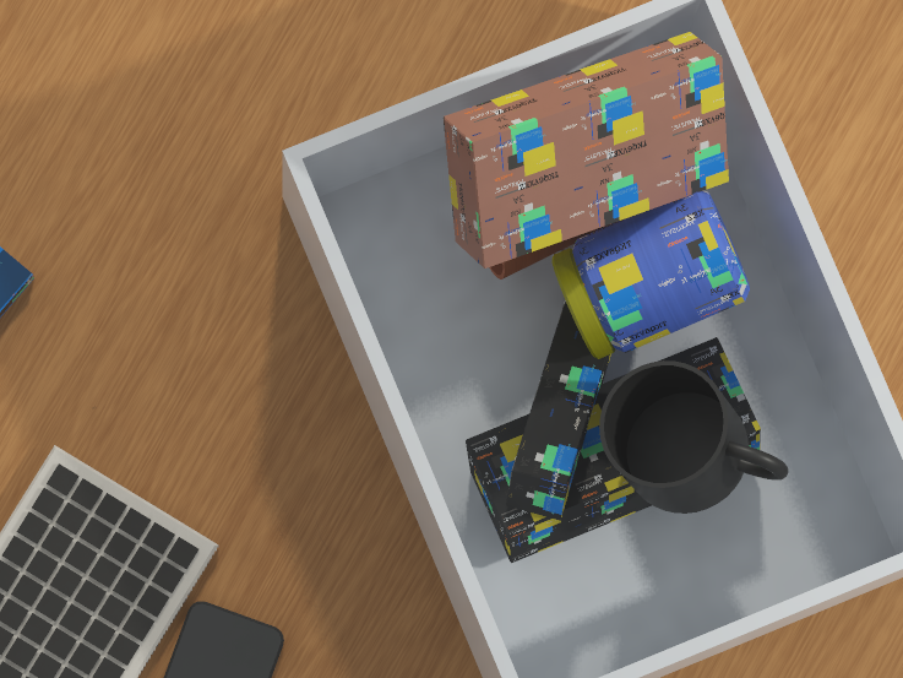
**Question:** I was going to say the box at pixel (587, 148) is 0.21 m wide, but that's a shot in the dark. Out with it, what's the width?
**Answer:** 0.1 m.

